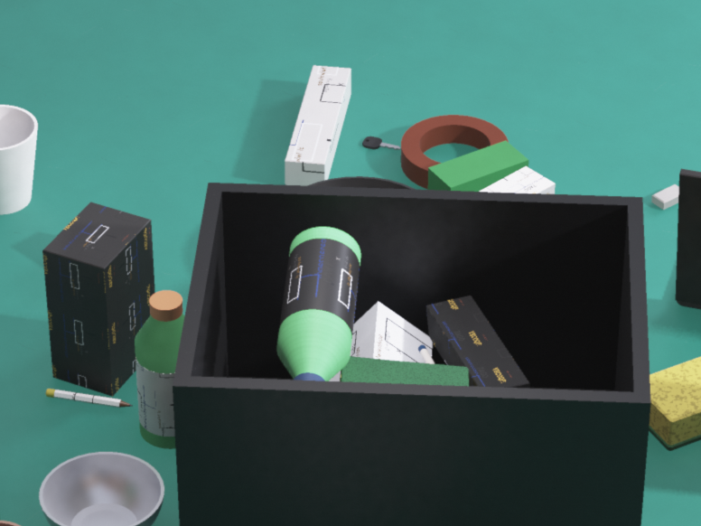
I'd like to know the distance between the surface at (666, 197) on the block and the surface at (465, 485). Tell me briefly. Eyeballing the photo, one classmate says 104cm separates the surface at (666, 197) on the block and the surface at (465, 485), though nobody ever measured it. Roughly 64cm in a straight line.
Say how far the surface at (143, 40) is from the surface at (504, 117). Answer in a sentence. I get 44cm.
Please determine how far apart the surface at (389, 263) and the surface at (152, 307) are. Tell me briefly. Somewhere around 23cm.
